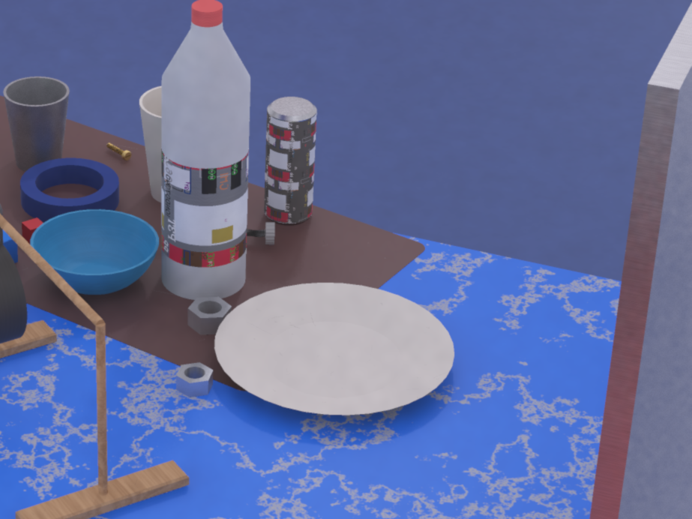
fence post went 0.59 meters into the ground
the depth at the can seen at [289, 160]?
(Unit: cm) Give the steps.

Real span ≈ 14.1 cm
Endpoints: (287, 225), (292, 97)
Apparent span = sqrt((292 - 287)^2 + (225 - 97)^2) = 128 px
Focal length ≈ 2170 px
Depth = focal length * real span / apparent span = 2170 * 14.1 / 128 = 239.0 cm
